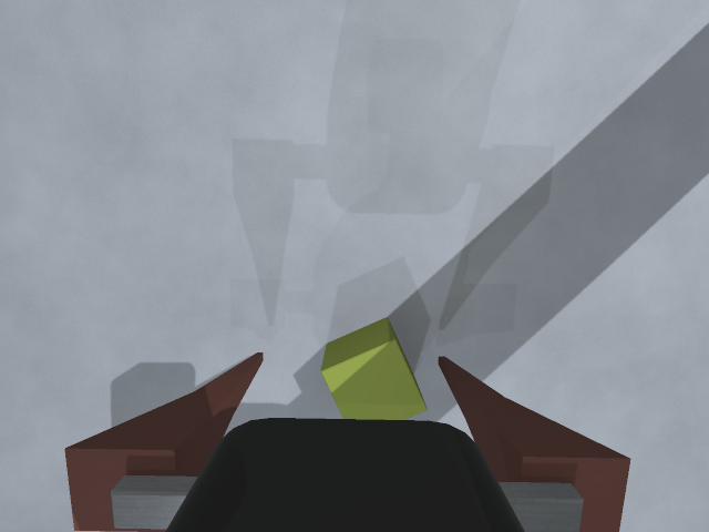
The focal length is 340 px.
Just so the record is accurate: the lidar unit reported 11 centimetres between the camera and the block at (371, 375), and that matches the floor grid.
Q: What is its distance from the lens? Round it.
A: 11 centimetres
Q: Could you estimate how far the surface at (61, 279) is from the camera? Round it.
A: 13 centimetres
